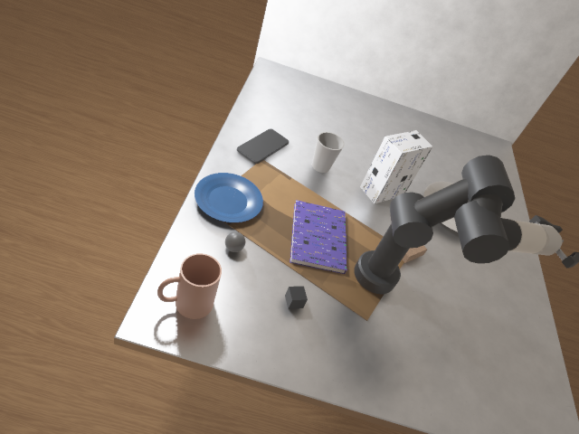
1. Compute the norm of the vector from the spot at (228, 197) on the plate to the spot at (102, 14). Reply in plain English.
About 262 cm apart.
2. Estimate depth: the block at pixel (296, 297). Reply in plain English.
About 94 cm from the camera.
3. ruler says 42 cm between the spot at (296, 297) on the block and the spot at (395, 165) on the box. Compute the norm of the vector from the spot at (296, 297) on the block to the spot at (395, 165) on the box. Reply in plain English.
I get 42 cm.
